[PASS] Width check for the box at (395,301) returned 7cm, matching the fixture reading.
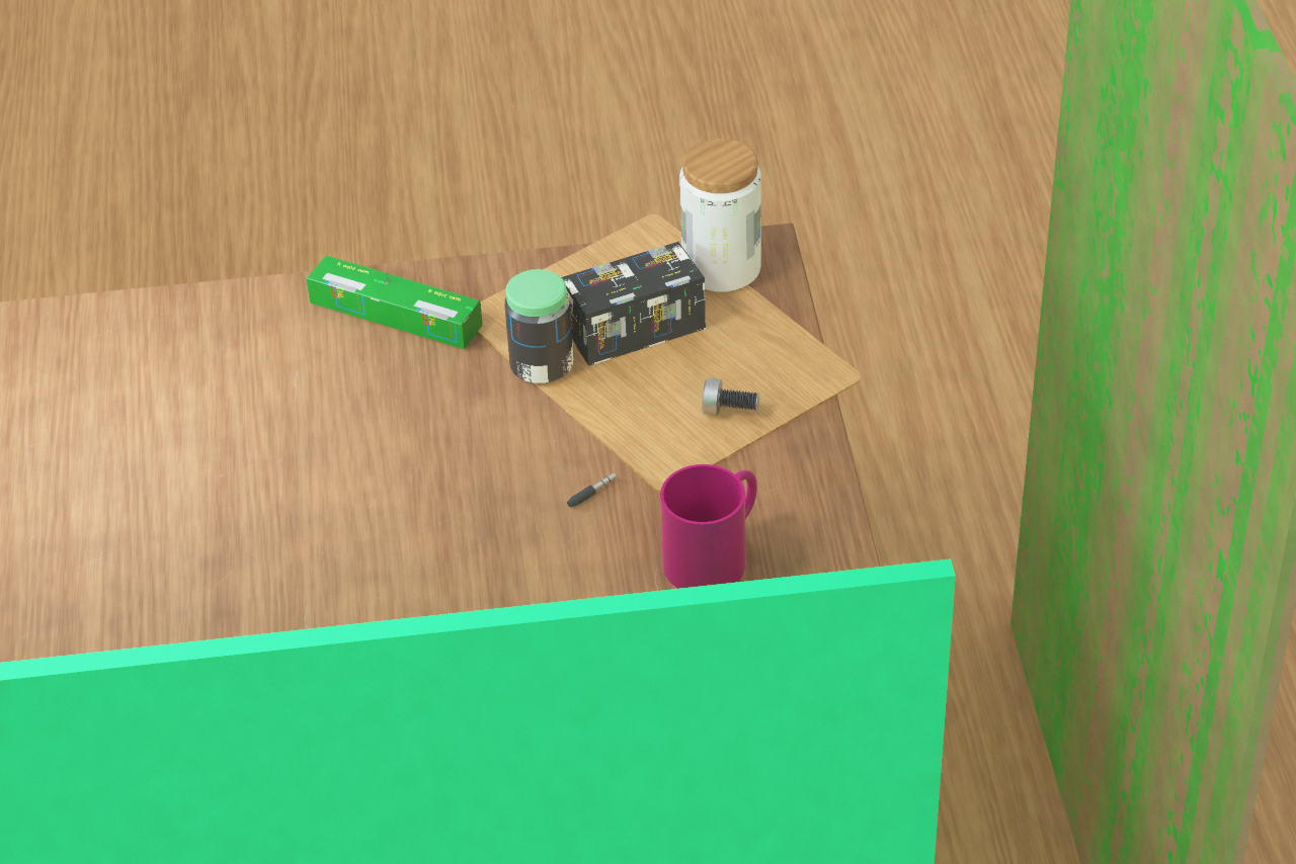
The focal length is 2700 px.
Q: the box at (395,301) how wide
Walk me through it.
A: Actual size: about 7.0 cm (as stated)
So the width is 7.0 cm.
